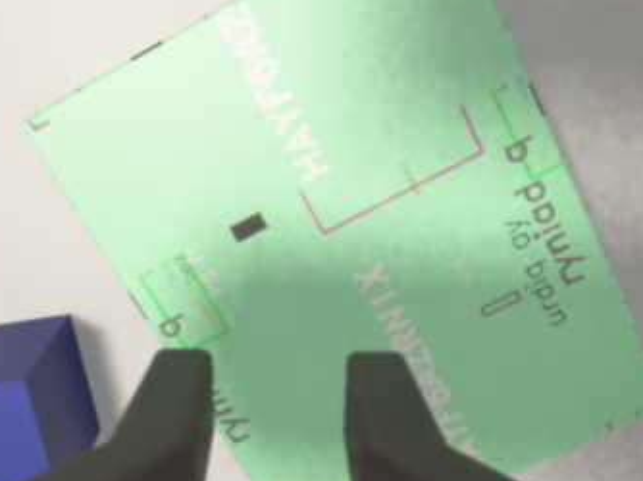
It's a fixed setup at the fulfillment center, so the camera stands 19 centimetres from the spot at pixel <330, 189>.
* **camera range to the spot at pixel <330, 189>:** 19 centimetres
